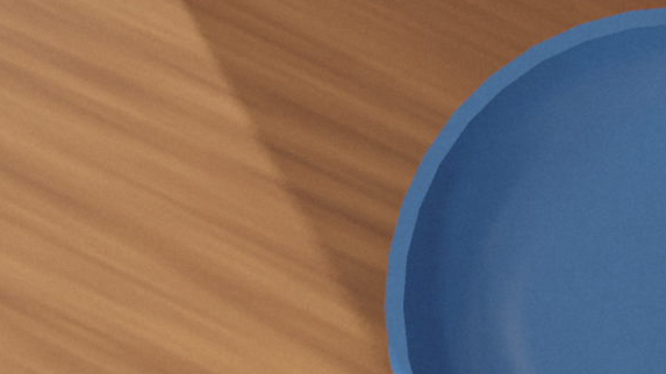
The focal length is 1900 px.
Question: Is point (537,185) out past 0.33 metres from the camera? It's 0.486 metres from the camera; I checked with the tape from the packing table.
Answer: Yes.

